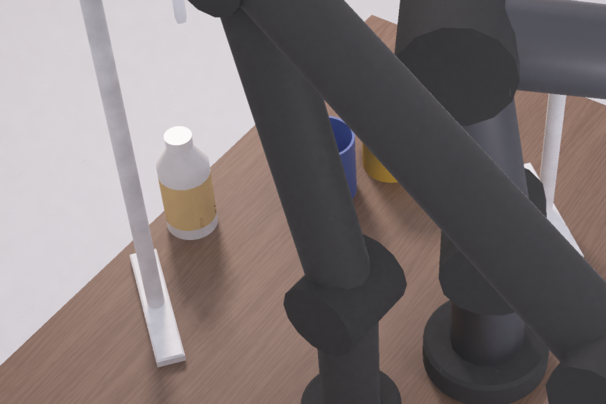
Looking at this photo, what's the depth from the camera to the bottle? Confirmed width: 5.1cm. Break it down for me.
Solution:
Real size = 5.1 cm (as stated)
Edges: (159, 187), (211, 178)
Size in pixels = sqrt((211 - 159)^2 + (187 - 178)^2) = 53 px
Focal length: about 1290 px
Distance from the camera = focal length * real size / size in pixels = 1290 * 5.1 / 53 = 124.1 cm
